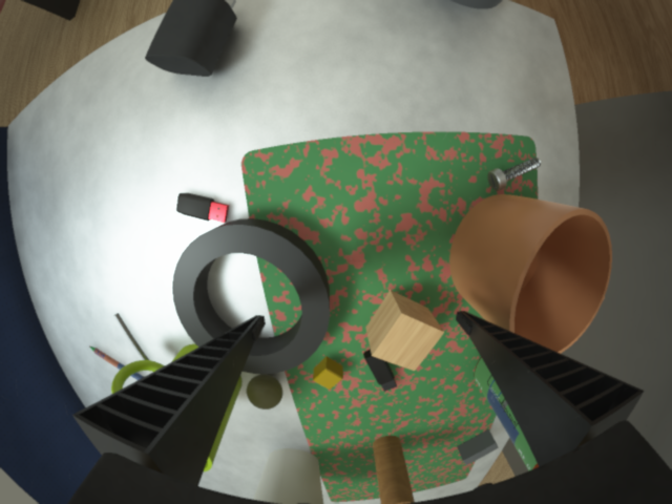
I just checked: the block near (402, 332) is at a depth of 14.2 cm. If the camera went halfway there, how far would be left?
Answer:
7.1 cm
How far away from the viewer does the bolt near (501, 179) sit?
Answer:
13.7 cm
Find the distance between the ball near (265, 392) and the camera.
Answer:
16.5 cm
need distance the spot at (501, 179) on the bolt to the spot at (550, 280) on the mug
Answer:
8.4 cm
